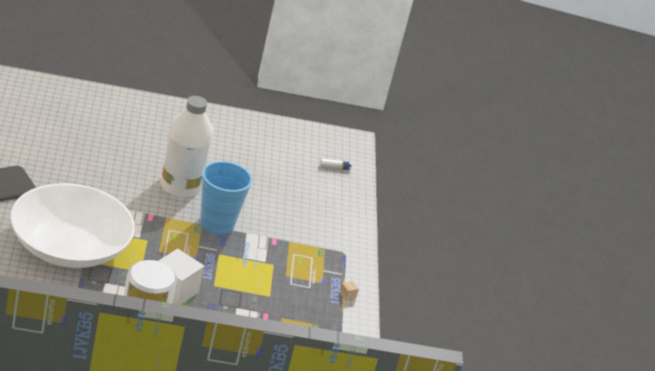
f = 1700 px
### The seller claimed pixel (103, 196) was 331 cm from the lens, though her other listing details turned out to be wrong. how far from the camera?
About 248 cm from the camera.

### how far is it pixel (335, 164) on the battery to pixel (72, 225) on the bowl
The distance is about 47 cm.

